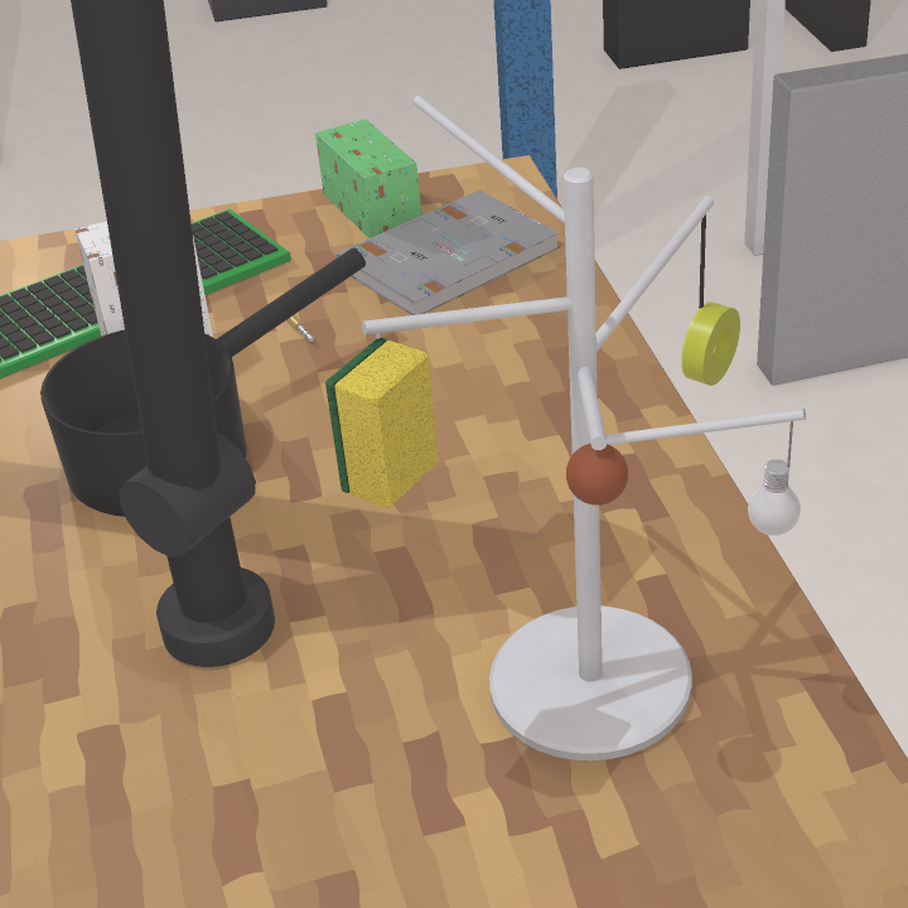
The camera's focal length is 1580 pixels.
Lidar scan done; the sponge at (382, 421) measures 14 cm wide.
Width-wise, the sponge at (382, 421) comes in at 14 cm.
